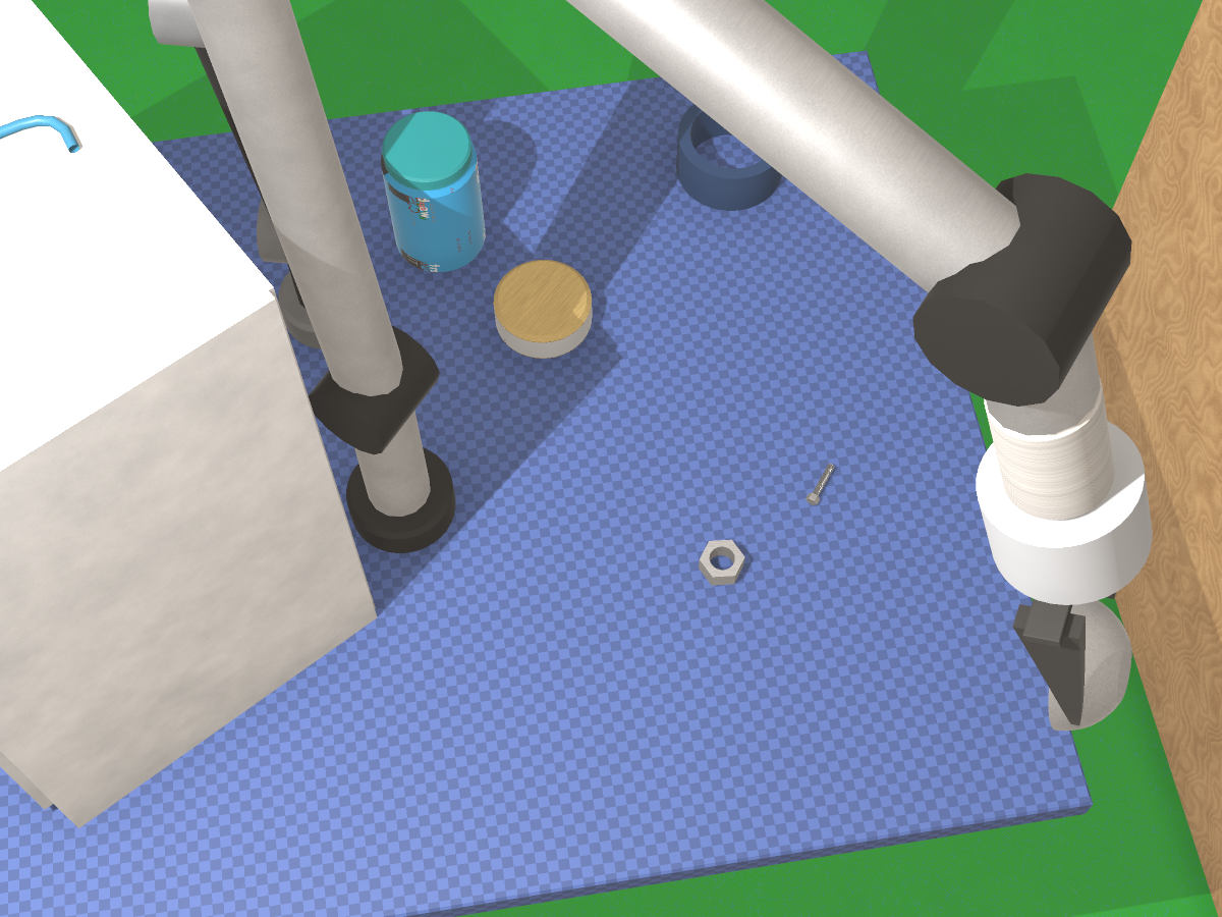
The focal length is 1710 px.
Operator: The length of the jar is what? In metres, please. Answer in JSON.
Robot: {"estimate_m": 0.15}
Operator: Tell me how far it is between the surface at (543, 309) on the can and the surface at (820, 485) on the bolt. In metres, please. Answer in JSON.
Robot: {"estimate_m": 0.28}
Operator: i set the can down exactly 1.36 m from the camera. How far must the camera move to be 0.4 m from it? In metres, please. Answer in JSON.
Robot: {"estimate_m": 0.96}
